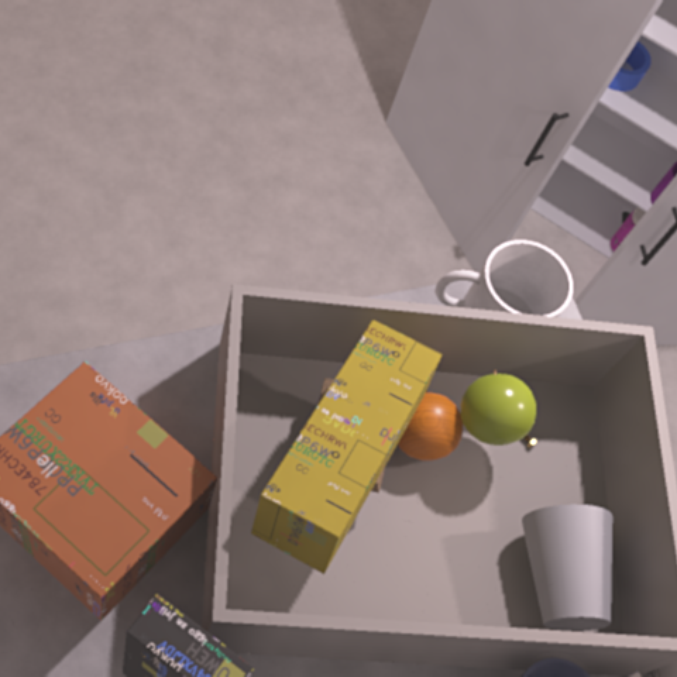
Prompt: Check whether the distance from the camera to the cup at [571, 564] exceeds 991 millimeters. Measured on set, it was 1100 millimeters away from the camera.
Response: yes

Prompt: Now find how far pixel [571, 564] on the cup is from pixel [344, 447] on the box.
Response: Straight line: 286 millimeters.

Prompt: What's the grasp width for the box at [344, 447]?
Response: 85 millimeters

